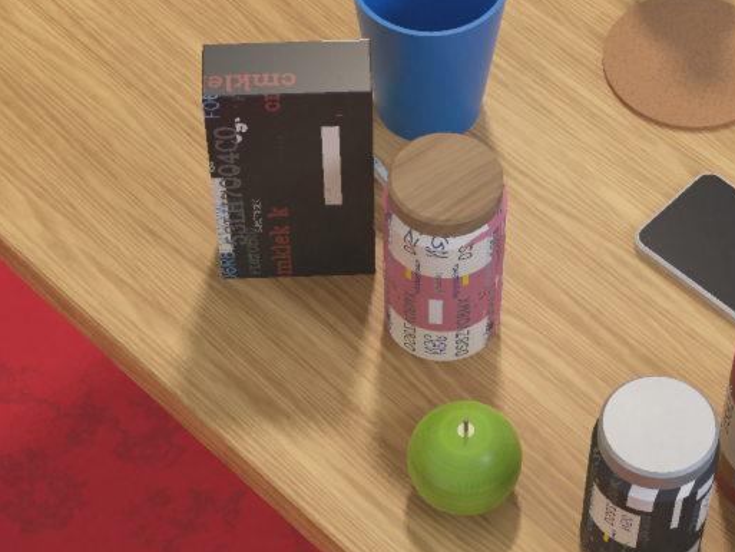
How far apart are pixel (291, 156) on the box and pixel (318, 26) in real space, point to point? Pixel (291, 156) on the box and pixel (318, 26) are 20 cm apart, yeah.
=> 20 cm
